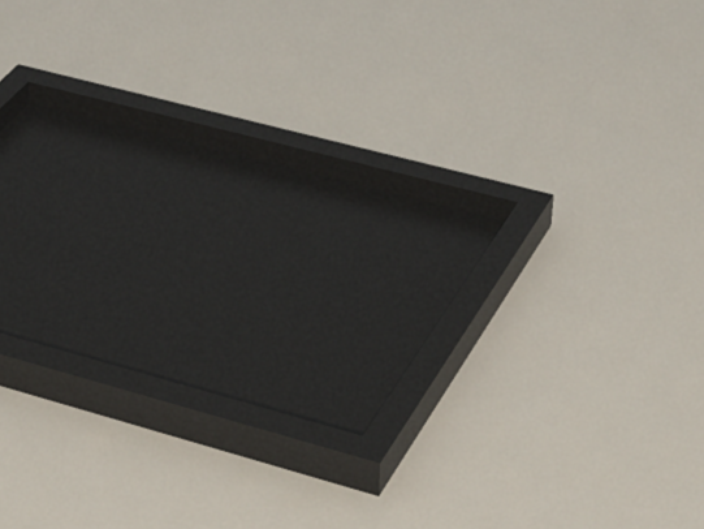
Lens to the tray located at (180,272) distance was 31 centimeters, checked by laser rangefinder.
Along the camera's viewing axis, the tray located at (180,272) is 31 centimeters out.
